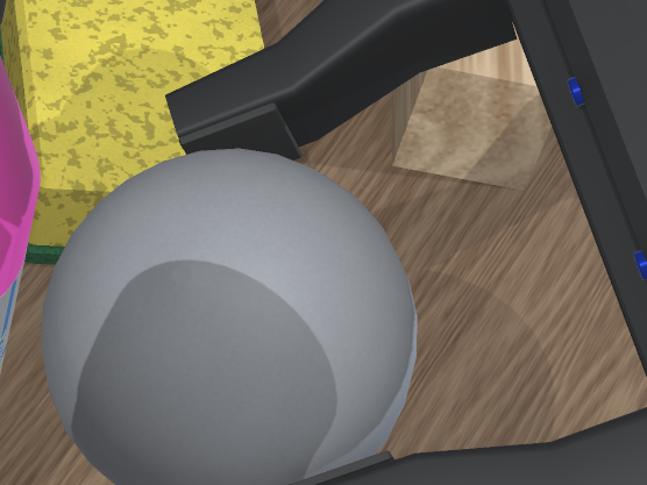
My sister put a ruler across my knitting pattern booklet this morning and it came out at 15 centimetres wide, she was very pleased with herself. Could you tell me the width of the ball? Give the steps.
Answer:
Distance: about 40.5 cm
Edge pixels: (75, 444), (378, 224)
Apparent span = sqrt((378 - 75)^2 + (444 - 224)^2) = 374 px
Focal length: about 2350 px
True span = distance * apparent span / focal length = 40.5 * 374 / 2350 = 6.4 cm
